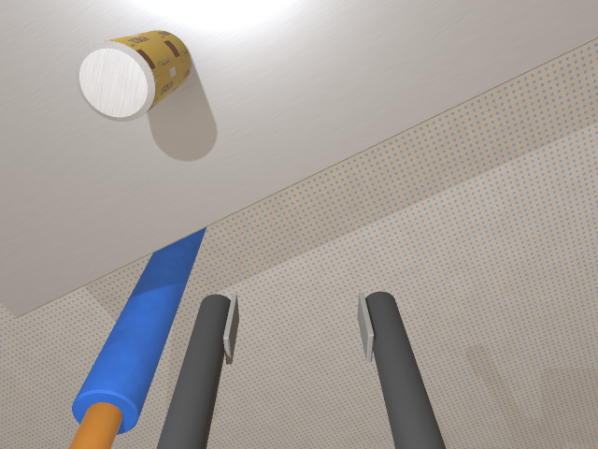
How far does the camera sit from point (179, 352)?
approx. 1.521 meters
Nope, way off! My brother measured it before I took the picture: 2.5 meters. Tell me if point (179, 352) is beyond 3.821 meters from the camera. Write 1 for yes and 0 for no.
0
